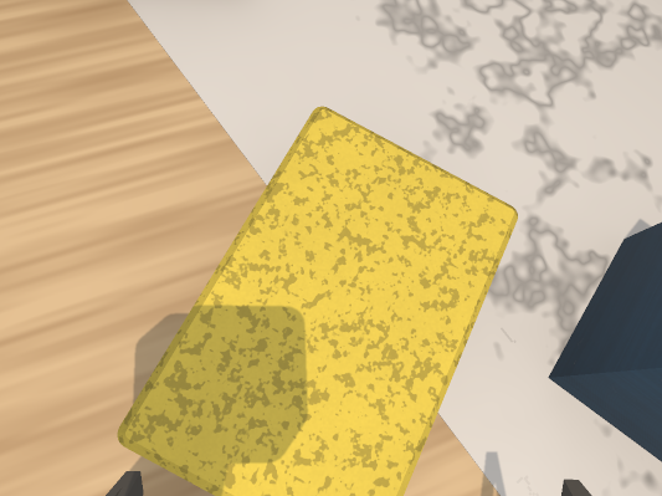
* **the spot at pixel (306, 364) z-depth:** 11.8 centimeters
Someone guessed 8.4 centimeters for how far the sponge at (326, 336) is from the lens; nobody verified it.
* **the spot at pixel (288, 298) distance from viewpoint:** 12.1 centimeters
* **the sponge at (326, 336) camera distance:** 12 centimeters
